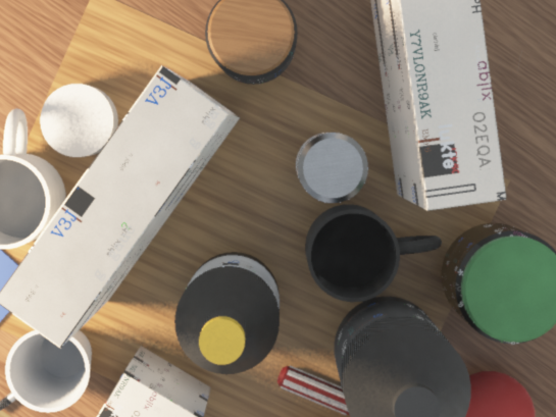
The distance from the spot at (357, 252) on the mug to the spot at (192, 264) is 0.138 m.
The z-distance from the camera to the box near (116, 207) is 1.1 m.
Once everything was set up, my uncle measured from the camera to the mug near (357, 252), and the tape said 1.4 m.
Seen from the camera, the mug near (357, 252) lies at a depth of 1.4 m.
